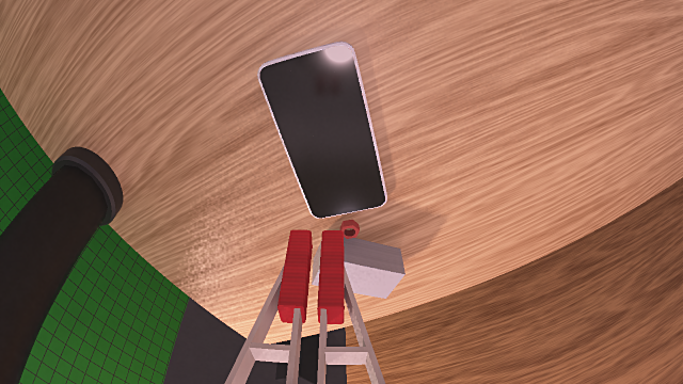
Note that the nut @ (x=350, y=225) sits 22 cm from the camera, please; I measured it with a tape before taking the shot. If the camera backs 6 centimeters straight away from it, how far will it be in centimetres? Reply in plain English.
That would be 28 centimeters.
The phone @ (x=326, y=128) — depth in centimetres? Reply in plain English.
The range from the camera to the phone @ (x=326, y=128) is 17.6 centimeters.
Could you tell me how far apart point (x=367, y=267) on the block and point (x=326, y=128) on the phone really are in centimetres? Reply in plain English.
From point (x=367, y=267) on the block to point (x=326, y=128) on the phone it is 10.1 centimeters.
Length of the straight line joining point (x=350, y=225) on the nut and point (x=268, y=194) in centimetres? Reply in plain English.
Going straight from point (x=350, y=225) on the nut to point (x=268, y=194) covers 6 centimeters.
